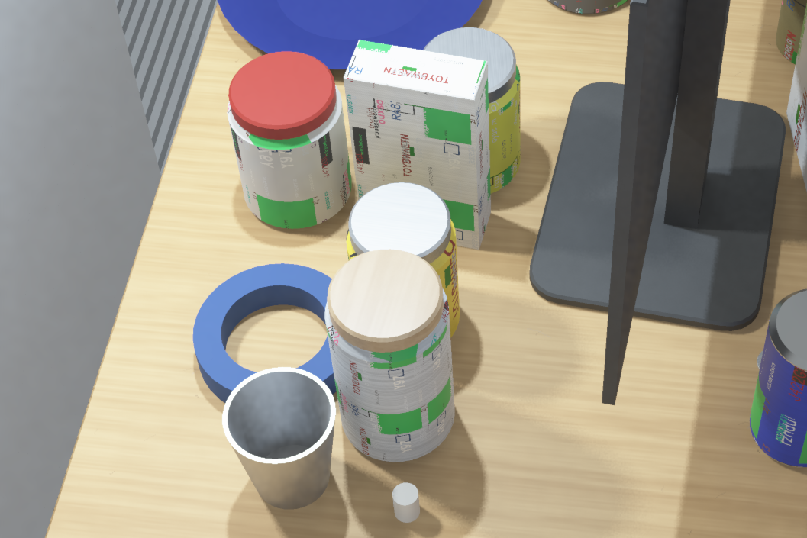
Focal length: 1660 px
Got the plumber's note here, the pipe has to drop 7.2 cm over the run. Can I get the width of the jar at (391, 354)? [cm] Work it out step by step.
Distance from the camera: about 105.5 cm
Opposite edges: (332, 364), (450, 346)
Apparent size = sqrt((450 - 332)^2 + (364 - 346)^2) = 119 px
Real size = distance from the camera * apparent size / focal length = 105.5 * 119 / 1660 = 7.6 cm
